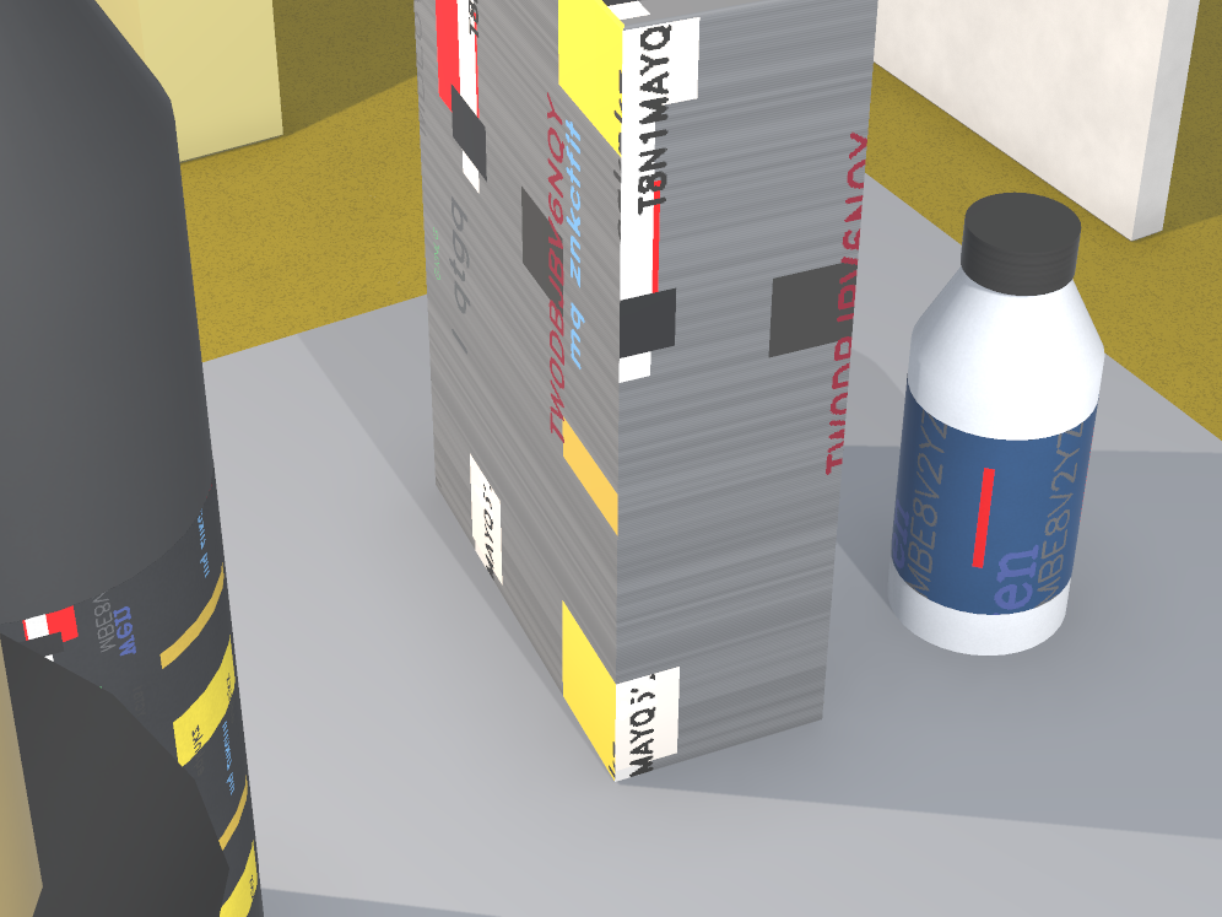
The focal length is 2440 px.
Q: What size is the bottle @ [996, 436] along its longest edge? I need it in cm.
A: approximately 13.2 cm
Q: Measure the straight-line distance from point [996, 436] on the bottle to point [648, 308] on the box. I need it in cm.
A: approximately 12.6 cm
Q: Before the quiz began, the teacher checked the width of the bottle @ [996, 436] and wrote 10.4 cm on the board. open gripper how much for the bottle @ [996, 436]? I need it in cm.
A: 10.4 cm
